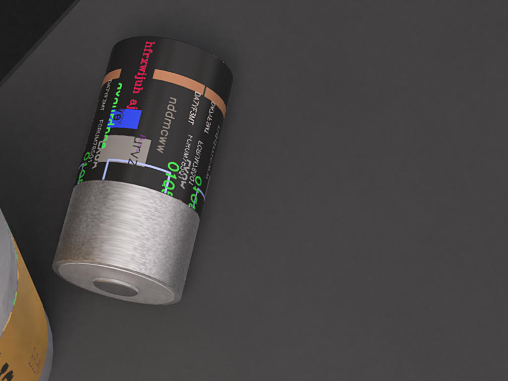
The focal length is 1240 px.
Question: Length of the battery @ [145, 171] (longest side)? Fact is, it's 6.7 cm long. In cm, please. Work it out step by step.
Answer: Actual size = 6.7 cm (given)
No estimate is needed, so the answer is 6.7 cm.
